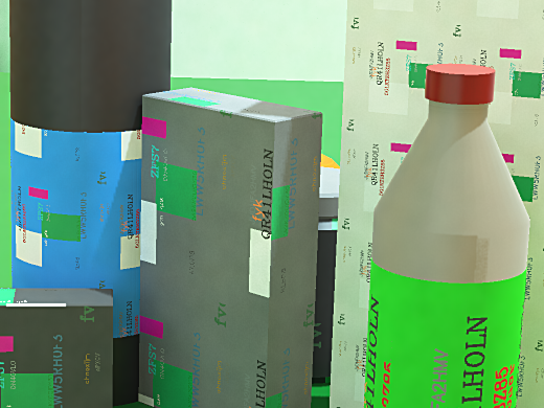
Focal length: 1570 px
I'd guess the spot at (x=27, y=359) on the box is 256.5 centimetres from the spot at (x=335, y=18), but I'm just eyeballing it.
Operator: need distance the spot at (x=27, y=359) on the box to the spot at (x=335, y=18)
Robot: ~319.5 centimetres
